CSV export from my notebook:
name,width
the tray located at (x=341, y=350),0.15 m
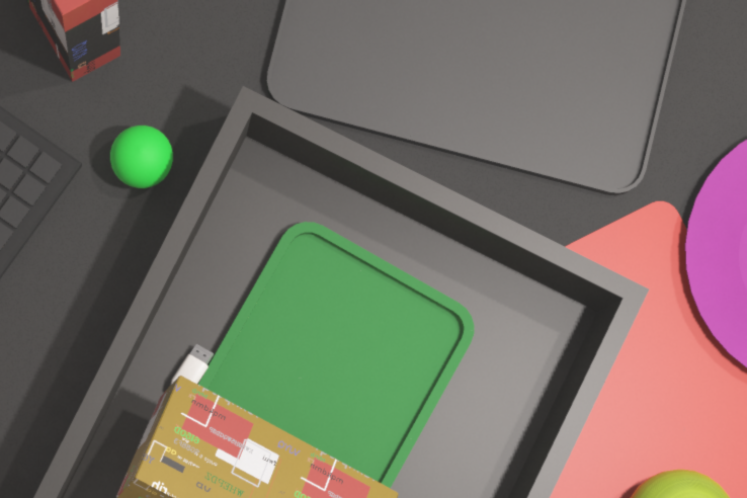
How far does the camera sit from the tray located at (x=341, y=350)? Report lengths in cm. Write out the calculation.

Physical size = 15.0 cm (from the question)
Endpoints: (247, 297), (436, 402)
Apparent size = sqrt((436 - 247)^2 + (402 - 297)^2) = 216 px
Focal length: about 1900 px
Depth = focal length * physical size / apparent size = 1900 * 15.0 / 216 = 131.9 cm
